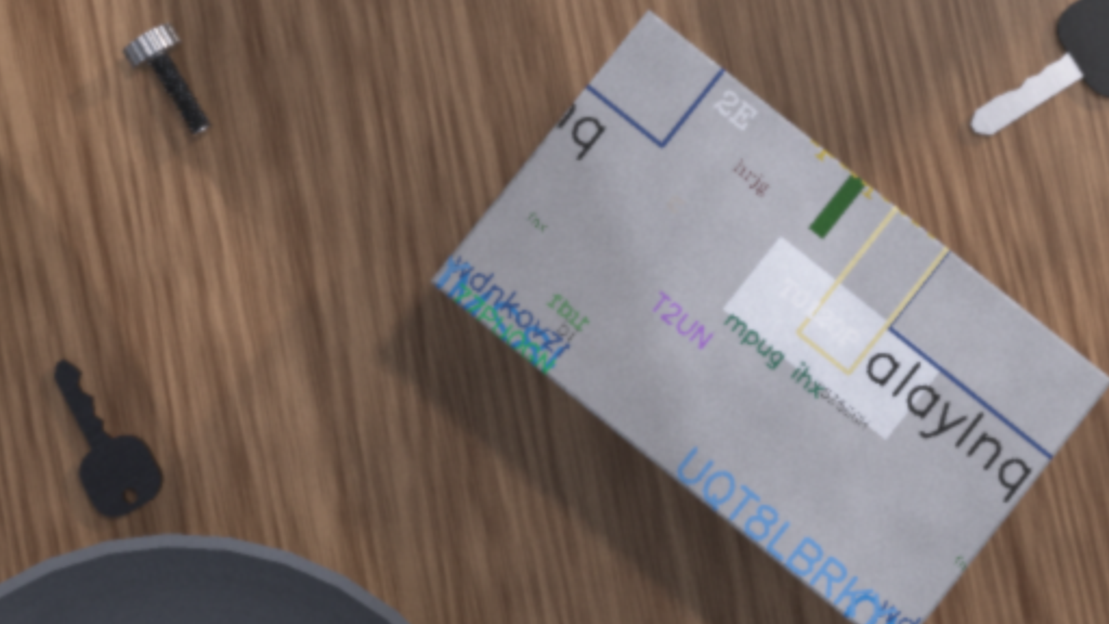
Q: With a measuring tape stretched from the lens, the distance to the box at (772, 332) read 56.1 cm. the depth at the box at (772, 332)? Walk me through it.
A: Distance = 56.1 cm (from the question)
No estimate is needed, so the answer is 56.1 cm.
